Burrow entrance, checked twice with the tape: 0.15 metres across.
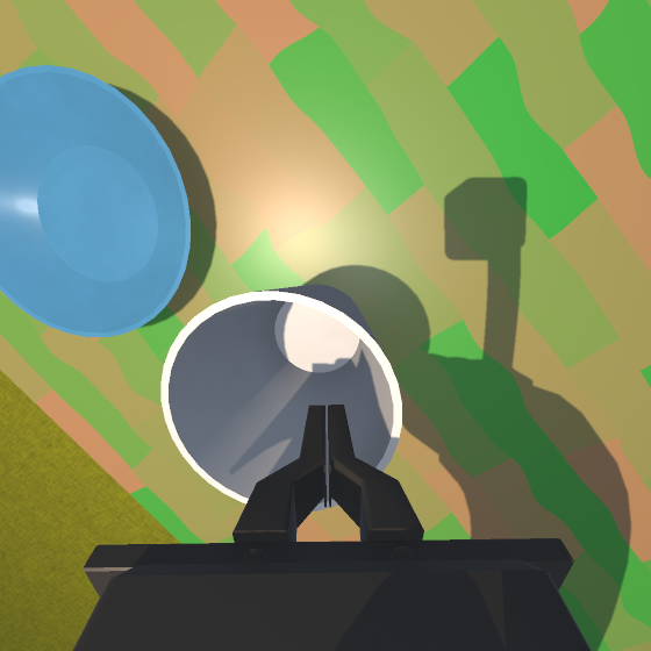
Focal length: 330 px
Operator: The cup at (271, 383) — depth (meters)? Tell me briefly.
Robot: Close to 0.194 metres.
